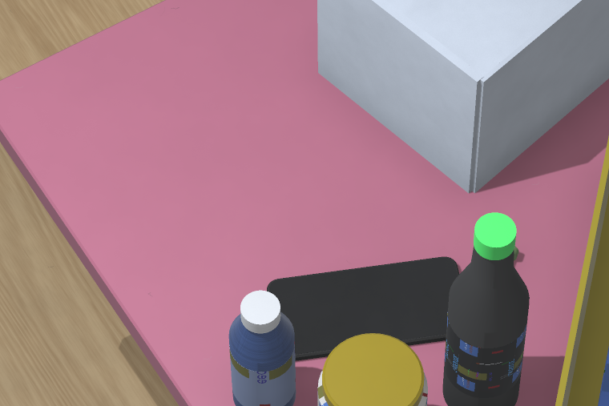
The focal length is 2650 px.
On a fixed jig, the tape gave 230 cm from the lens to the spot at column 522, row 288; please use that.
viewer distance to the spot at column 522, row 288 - 230 cm
